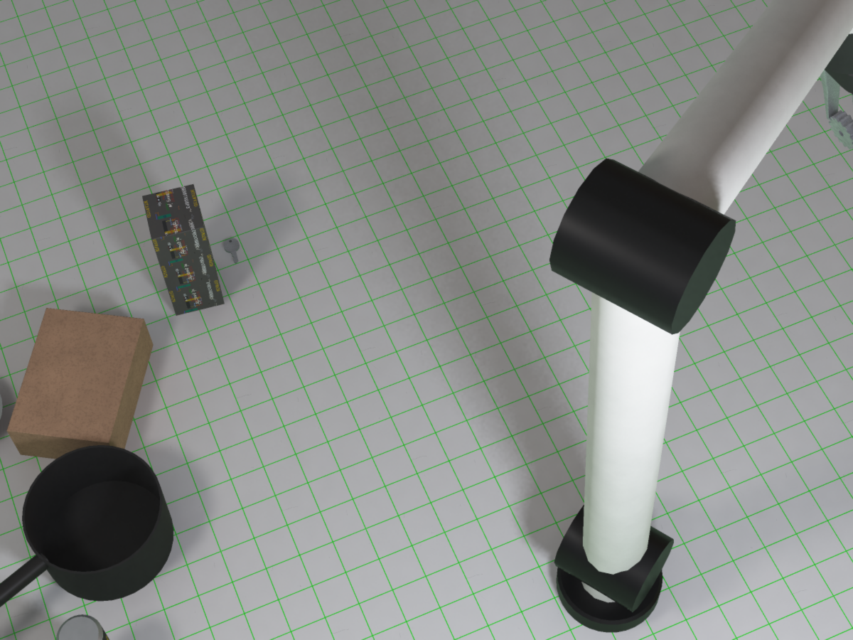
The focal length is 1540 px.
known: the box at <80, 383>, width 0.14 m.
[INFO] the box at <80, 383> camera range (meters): 1.88
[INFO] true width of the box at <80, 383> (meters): 0.14
